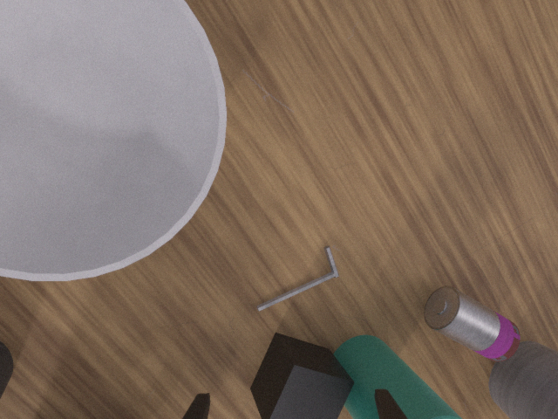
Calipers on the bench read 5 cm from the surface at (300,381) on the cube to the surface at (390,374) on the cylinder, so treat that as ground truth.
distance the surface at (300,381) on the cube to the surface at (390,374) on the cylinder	5 cm
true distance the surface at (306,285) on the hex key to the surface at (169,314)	8 cm
